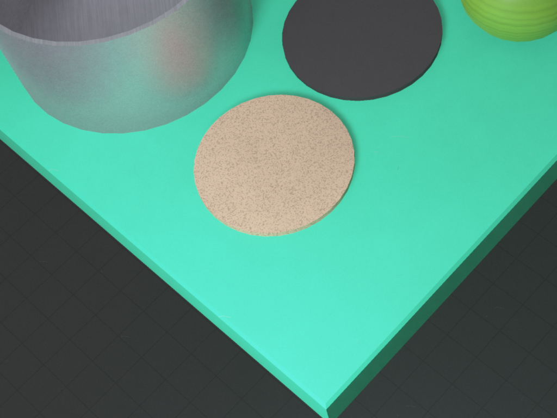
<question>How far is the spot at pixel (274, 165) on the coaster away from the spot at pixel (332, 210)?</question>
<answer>0.047 m</answer>
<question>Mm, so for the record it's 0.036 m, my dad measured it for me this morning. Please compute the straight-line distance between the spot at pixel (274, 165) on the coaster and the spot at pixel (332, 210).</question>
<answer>I get 0.036 m.</answer>
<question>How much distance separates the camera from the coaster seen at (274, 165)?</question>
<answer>That's 0.51 m.</answer>
